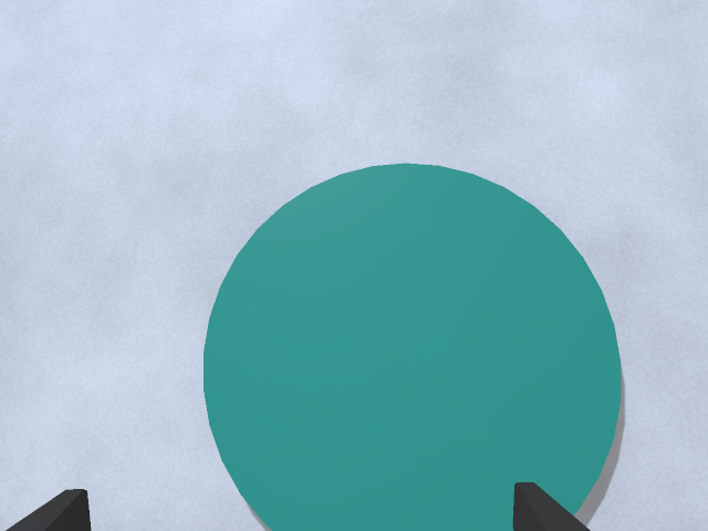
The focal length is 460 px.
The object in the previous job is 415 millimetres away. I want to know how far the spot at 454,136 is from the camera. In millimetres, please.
approx. 130 millimetres
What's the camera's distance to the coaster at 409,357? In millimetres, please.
approx. 114 millimetres
